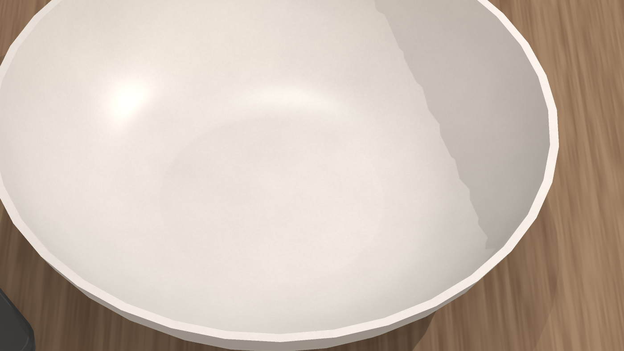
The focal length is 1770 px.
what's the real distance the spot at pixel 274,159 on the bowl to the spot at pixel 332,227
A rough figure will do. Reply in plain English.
About 4cm.

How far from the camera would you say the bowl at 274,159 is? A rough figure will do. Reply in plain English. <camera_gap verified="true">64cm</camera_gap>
64cm from the camera.

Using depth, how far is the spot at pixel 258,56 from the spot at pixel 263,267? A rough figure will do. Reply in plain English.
10cm

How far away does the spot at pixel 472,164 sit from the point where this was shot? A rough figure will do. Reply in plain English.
Depth: 62cm.

